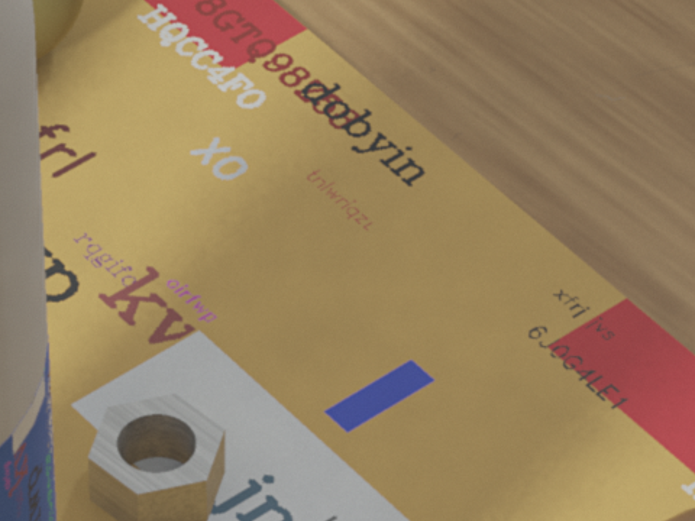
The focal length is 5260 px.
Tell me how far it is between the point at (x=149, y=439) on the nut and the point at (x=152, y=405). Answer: 0.3 inches
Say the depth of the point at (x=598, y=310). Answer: 45.2 inches
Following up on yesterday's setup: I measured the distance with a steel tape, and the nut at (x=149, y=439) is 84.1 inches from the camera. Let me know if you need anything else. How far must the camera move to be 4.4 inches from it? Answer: 79.7 inches
